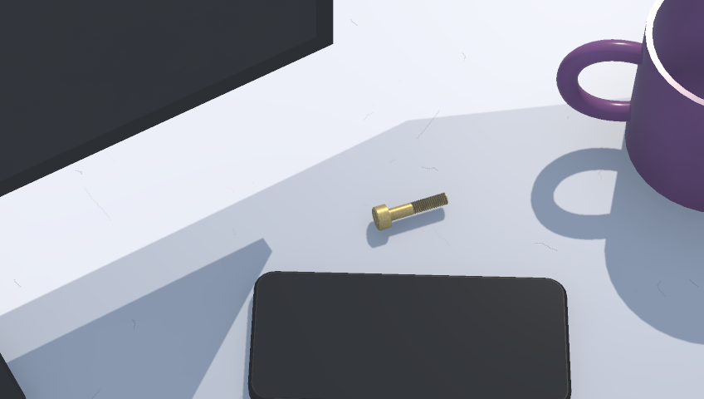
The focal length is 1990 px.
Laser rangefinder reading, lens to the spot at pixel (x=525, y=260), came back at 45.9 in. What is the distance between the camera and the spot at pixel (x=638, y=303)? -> 45.3 in
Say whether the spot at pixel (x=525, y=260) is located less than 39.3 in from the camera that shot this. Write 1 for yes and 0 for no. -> 0
